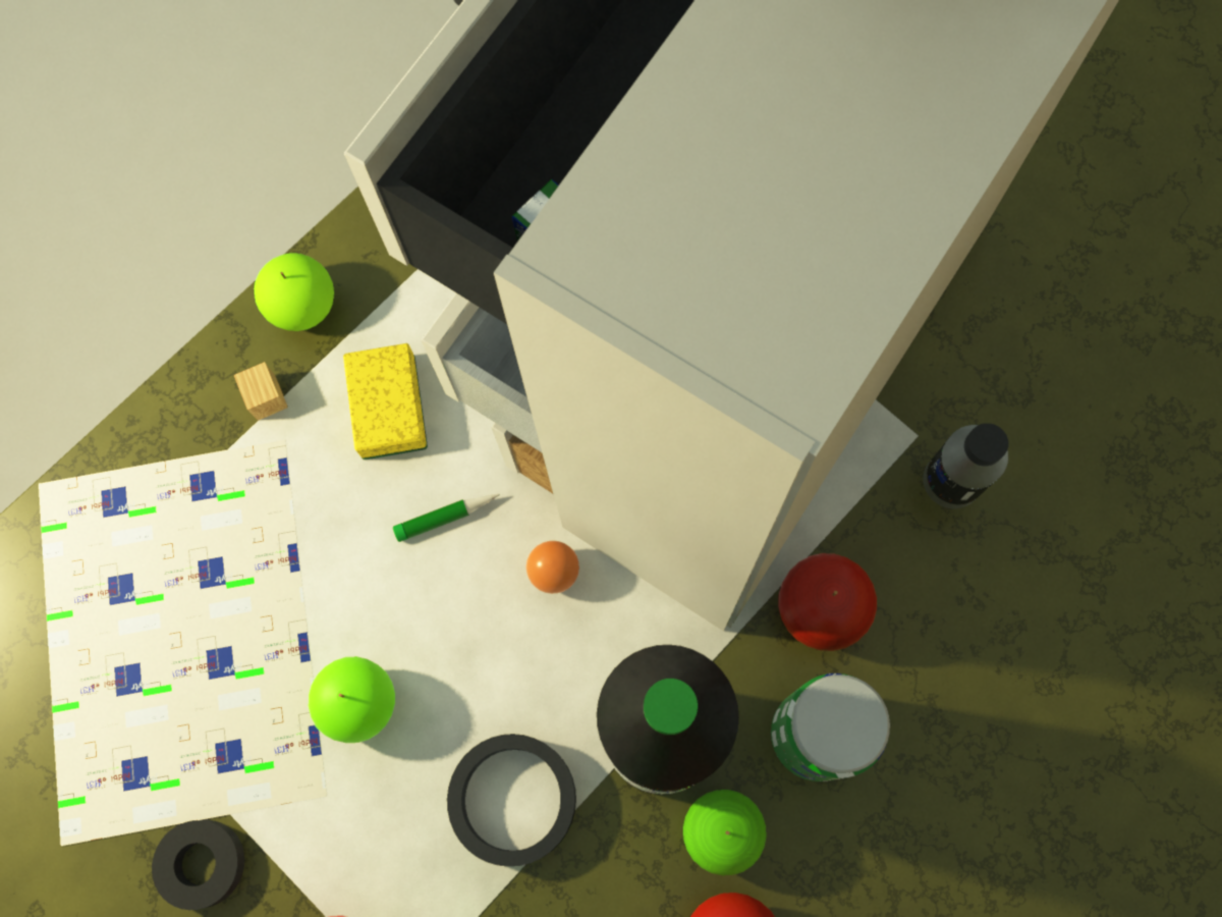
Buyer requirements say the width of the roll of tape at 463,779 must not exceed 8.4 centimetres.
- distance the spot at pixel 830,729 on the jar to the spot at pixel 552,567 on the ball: 25.5 centimetres
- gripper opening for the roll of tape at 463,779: 9.8 centimetres
